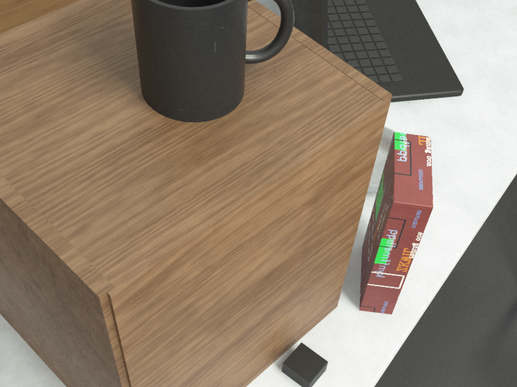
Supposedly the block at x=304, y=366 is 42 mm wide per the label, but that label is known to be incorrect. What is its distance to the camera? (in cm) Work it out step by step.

Actual span ≈ 3.9 cm
Edge pixels: (289, 355), (319, 377)
Apparent span = √((319 − 289)² + (377 − 355)²) = 37 px
Focal length ≈ 700 px
Depth = focal length × actual span ÷ apparent span = 700 × 3.9 ÷ 37 = 73.8 cm
